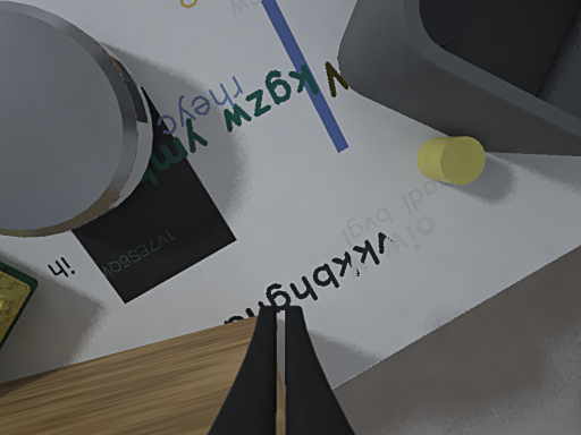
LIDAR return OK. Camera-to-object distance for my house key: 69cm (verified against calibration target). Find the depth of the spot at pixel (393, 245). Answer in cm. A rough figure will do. 20cm
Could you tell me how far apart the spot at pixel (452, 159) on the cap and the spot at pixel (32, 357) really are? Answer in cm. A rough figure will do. 22cm
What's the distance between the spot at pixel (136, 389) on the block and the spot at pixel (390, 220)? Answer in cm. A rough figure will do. 14cm
